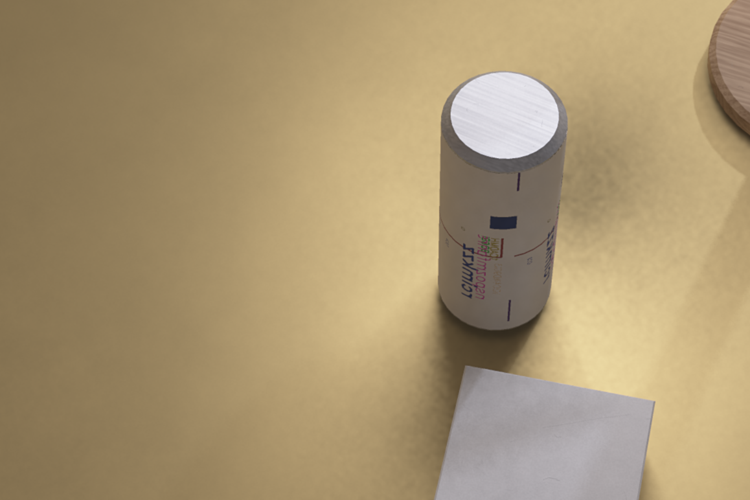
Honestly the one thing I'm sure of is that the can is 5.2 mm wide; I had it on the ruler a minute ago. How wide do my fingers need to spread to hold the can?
That 5.2 mm doesn't fit this picture. I'd estimate 5.2 centimeters.

